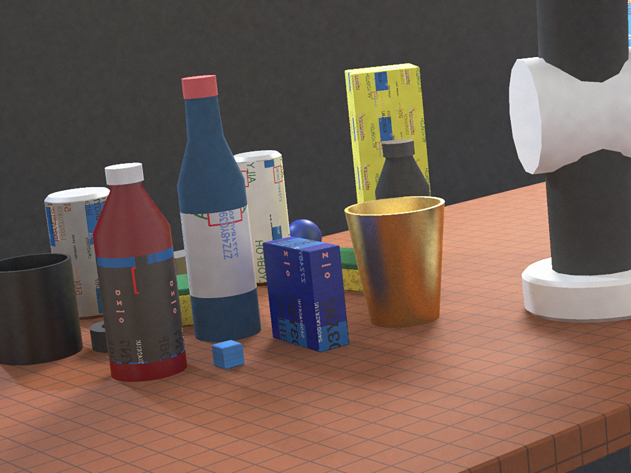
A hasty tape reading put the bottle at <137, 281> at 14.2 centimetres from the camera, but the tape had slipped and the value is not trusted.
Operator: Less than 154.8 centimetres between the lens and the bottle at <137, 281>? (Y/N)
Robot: Y
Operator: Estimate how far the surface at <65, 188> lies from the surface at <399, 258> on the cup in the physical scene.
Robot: approximately 74.5 centimetres
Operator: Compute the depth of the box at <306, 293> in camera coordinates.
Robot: approximately 120 centimetres
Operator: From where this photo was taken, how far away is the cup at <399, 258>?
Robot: approximately 123.4 centimetres
